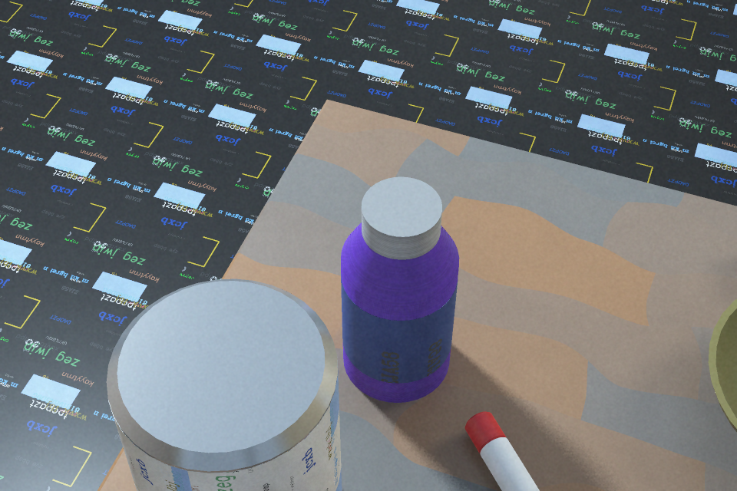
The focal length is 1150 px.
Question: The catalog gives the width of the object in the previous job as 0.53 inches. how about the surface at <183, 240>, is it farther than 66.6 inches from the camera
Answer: Nope.

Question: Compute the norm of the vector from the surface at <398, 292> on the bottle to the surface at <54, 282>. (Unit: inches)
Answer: 42.3

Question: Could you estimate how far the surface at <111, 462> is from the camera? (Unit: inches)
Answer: 49.7

